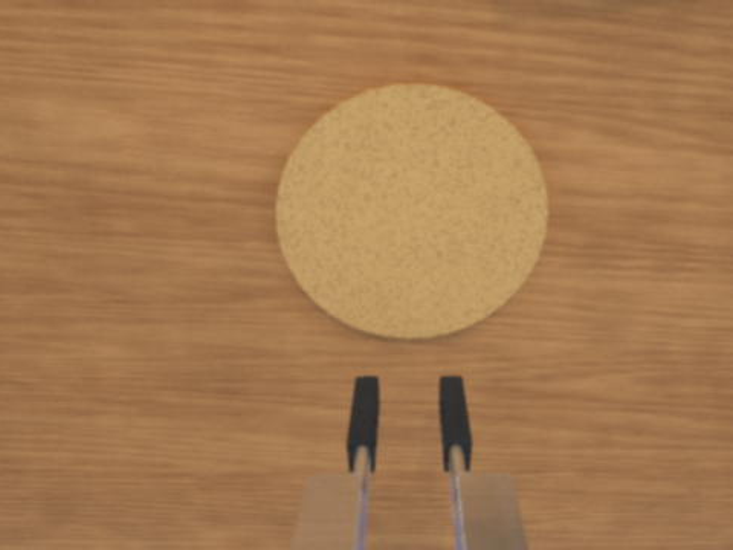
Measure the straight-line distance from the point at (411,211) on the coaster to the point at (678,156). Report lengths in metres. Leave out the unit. 0.085
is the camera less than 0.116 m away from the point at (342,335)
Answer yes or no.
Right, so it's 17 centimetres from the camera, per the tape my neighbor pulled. No
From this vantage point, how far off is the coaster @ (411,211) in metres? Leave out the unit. 0.14
